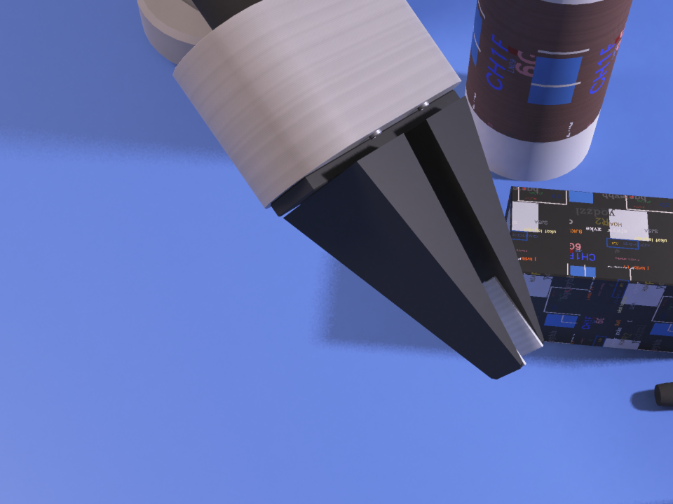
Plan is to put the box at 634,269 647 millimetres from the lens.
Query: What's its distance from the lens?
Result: Approximately 570 millimetres.
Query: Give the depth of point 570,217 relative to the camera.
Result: Approximately 589 millimetres.
